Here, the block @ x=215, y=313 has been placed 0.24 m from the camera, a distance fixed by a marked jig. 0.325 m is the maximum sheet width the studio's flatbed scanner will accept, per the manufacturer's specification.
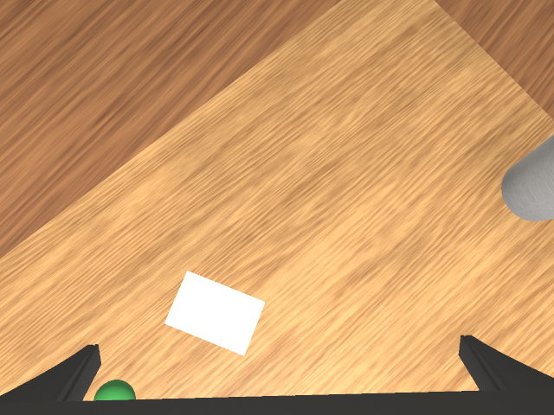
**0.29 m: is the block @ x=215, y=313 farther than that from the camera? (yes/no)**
No

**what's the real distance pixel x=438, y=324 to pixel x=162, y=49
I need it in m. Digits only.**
0.245

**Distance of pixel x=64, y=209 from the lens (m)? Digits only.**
0.291

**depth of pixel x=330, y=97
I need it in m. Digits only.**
0.316

